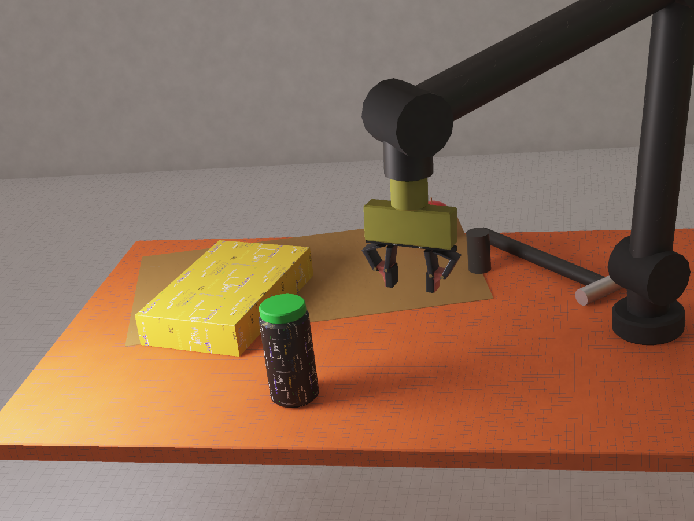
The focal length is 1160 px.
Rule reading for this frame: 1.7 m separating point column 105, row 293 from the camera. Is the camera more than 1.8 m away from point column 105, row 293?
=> no
